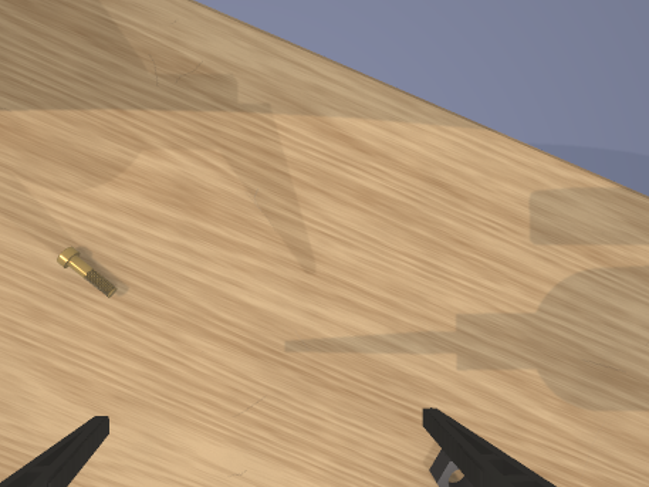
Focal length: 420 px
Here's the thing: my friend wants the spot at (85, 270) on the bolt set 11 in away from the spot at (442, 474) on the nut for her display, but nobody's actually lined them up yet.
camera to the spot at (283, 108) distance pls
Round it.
7 in
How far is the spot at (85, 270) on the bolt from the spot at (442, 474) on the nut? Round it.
7 in
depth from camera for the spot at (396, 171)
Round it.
8 in
